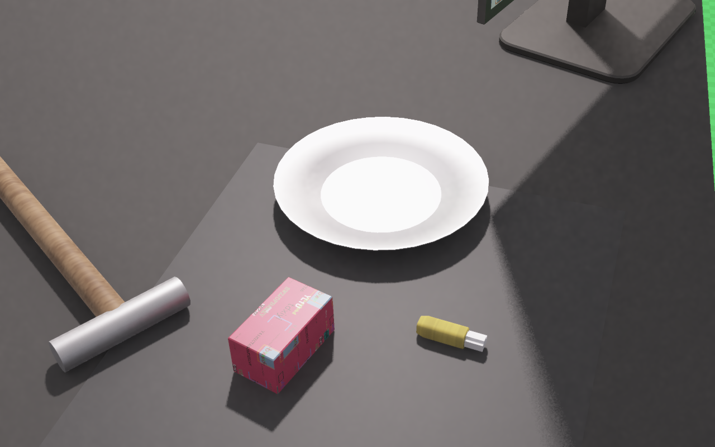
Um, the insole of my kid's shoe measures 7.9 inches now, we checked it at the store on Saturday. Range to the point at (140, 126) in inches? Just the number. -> 37.4
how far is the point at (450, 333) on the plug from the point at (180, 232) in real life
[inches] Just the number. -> 10.7
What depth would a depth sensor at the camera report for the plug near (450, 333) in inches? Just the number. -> 27.6
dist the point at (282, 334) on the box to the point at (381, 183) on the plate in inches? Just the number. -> 9.4
